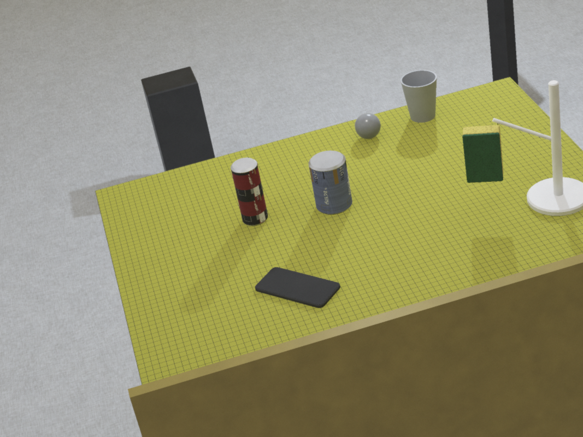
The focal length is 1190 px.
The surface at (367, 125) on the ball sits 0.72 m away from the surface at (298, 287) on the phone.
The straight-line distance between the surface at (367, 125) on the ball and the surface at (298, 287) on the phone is 0.72 m.
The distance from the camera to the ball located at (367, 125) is 3.53 m.
